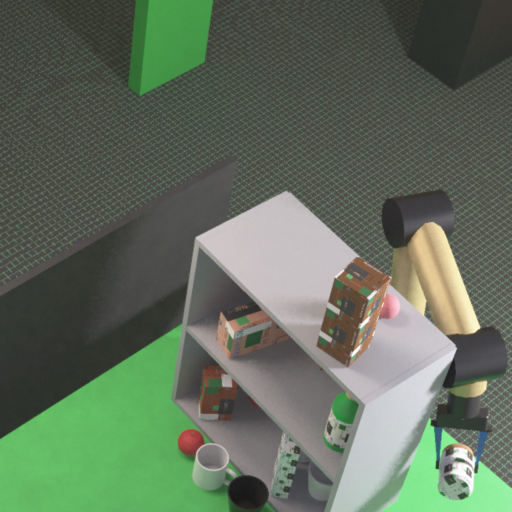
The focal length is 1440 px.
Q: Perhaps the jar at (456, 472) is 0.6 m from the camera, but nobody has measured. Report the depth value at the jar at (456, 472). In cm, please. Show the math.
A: Actual size ≈ 6.9 cm
Endpoints: (439, 471), (472, 473)
Apparent size = sqrt((472 - 439)^2 + (473 - 471)^2) = 33 px
Depth = focal length * actual size / apparent size = 1440 * 6.9 / 33 = 301.1 cm
